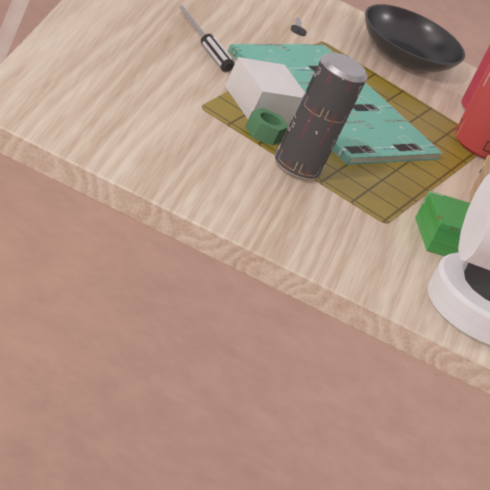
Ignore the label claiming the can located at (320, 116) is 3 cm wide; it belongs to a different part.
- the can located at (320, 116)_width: 5 cm
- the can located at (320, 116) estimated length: 14 cm
